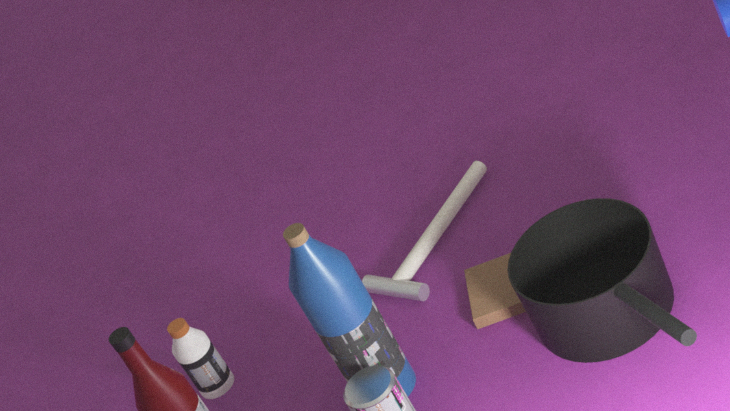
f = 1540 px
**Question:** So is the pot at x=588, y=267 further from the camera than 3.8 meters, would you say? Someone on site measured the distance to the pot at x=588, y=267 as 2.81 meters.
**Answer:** No.

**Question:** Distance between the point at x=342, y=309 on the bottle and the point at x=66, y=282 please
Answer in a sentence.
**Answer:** Going straight from the point at x=342, y=309 on the bottle to the point at x=66, y=282 covers 1.09 meters.

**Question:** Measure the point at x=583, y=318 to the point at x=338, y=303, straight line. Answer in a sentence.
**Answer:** As the crow flies, the point at x=583, y=318 to the point at x=338, y=303 is 0.41 meters.

